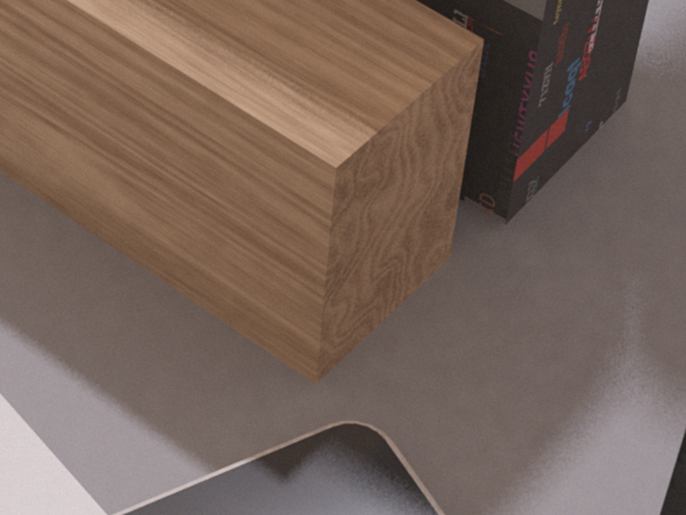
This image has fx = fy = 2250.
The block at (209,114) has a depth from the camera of 49.7 cm.
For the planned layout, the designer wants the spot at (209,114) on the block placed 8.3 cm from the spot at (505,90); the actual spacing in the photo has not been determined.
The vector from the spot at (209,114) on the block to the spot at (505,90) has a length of 8.1 cm.
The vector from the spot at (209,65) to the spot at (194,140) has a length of 2 cm.
